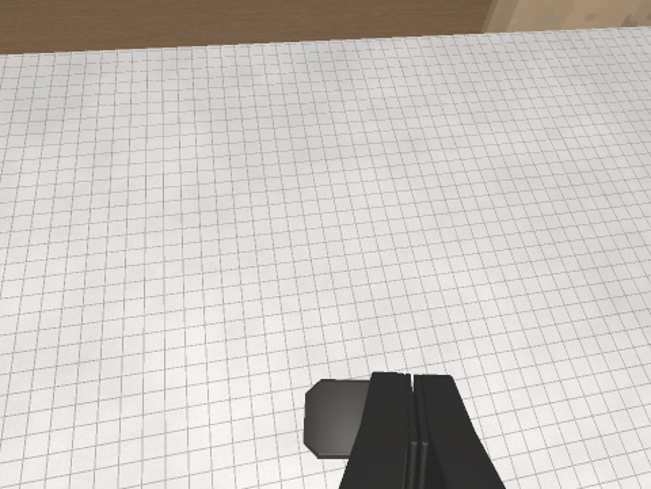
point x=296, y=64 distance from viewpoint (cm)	29.3
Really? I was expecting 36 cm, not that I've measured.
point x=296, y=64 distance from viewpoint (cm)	29.3
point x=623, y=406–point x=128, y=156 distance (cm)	26.3
